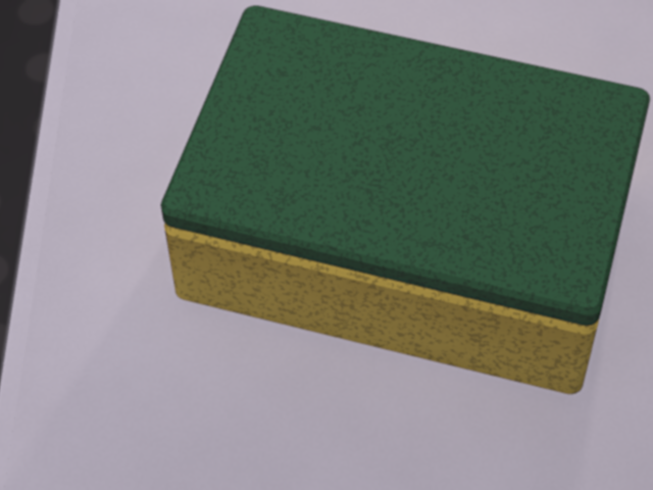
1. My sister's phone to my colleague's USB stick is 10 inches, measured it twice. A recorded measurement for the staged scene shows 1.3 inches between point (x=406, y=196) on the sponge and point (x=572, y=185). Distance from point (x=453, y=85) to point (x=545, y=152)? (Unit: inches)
About 1 inch.
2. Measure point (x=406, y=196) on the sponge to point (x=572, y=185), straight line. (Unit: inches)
1.3 inches.
